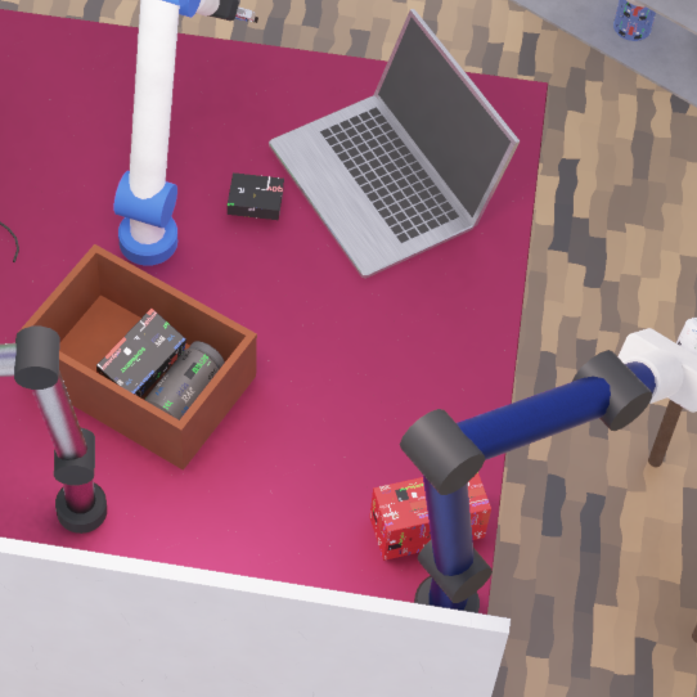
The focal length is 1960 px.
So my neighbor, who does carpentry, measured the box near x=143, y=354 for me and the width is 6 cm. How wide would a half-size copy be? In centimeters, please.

3

